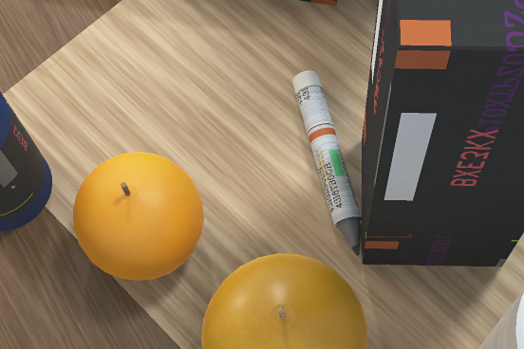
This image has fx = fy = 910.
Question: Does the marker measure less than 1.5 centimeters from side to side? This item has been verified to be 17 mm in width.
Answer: No

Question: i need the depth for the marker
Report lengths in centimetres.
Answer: 58 centimeters

